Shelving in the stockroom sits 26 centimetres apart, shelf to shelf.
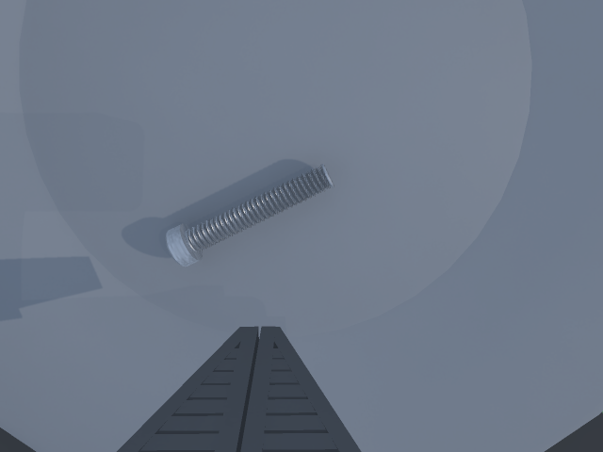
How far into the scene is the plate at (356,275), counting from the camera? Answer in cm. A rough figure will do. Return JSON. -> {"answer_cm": 15}
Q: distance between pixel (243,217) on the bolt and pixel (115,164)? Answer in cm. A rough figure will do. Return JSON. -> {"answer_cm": 4}
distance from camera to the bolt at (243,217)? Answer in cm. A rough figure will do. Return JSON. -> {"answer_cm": 14}
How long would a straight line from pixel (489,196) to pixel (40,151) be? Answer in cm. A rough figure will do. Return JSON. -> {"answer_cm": 14}
